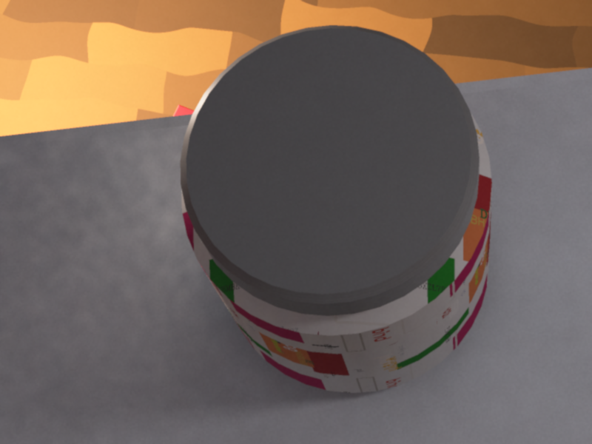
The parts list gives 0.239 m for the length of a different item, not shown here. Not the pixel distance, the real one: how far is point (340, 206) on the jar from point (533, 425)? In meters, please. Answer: 0.114m
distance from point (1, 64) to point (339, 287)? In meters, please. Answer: 0.72m
